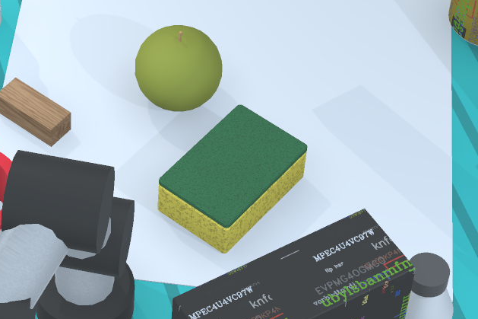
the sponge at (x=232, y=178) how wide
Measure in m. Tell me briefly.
Just about 0.08m.

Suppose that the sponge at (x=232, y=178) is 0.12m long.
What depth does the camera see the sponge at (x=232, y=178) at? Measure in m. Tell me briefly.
That's 1.55m.

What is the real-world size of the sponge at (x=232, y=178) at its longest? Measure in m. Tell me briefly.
It's 0.12m long.

